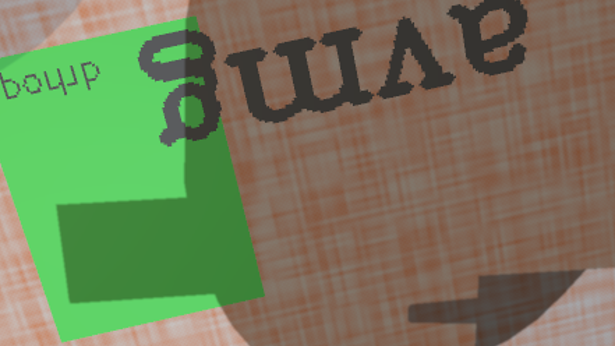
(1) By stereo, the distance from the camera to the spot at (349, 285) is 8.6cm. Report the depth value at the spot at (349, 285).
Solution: The z-distance from the camera to the spot at (349, 285) is 8.6cm.
